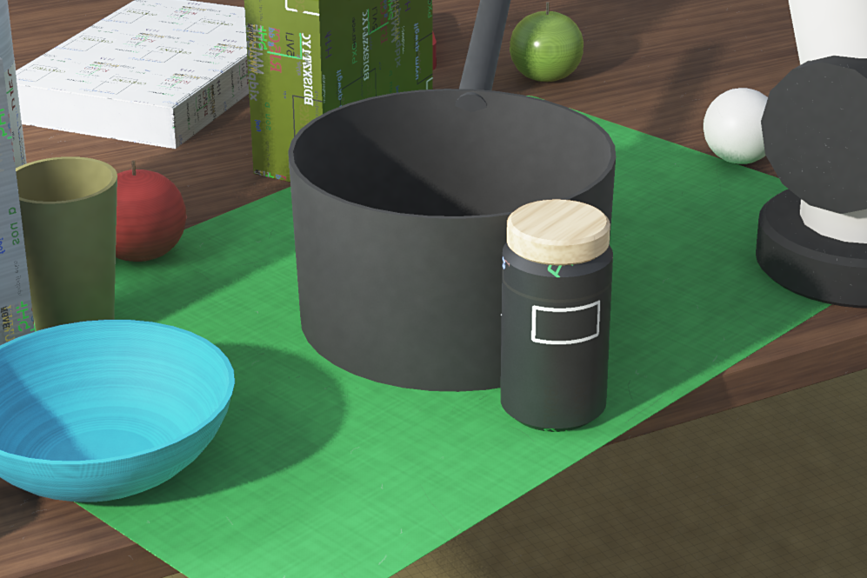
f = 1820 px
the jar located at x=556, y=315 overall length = 13.1cm
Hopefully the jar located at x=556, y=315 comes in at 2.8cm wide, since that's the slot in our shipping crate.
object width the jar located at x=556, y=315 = 6cm
